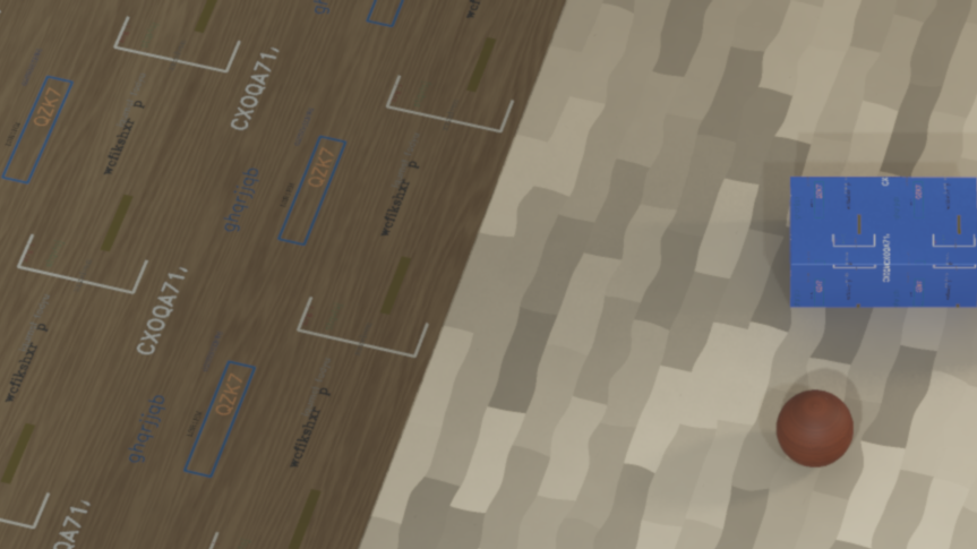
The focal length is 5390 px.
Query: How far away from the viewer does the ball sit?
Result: Around 4.57 metres
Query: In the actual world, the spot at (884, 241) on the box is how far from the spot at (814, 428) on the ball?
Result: Around 0.21 metres
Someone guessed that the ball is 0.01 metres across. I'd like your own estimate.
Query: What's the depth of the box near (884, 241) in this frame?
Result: Around 4.69 metres
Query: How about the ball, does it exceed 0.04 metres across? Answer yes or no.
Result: Yes
